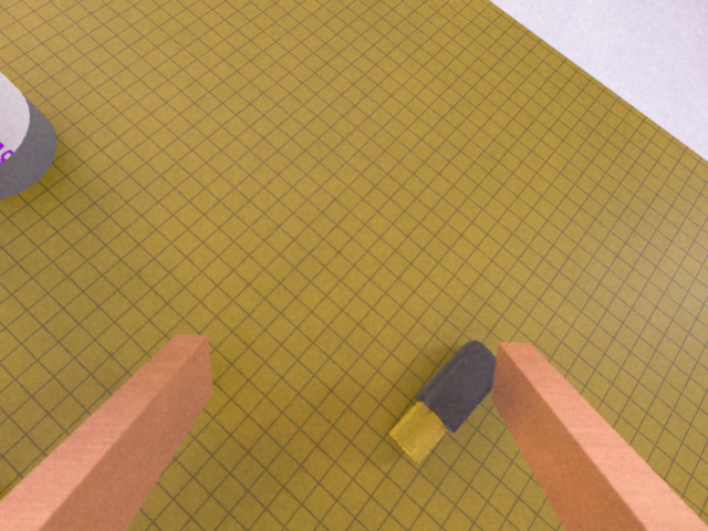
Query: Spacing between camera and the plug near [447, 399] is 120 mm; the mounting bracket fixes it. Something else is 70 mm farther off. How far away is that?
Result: 190 mm
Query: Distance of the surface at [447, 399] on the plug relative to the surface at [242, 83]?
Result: About 150 mm
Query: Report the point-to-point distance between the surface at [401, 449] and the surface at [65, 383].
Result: About 113 mm
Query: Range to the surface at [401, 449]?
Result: About 126 mm
